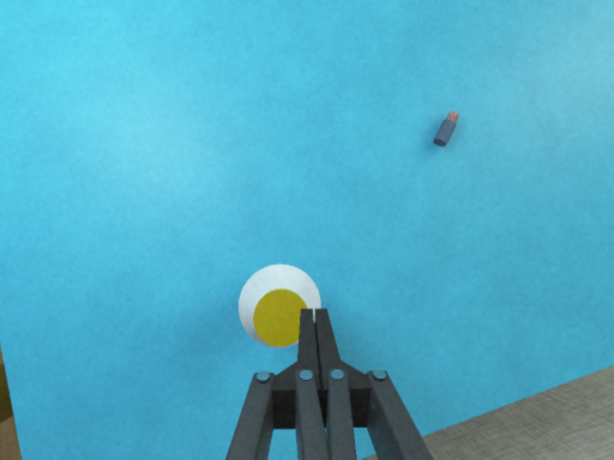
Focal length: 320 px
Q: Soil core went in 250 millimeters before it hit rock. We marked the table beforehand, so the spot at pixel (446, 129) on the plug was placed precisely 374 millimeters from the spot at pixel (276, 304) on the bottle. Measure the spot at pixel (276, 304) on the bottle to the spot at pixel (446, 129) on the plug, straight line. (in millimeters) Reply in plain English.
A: It comes to 374 millimeters.
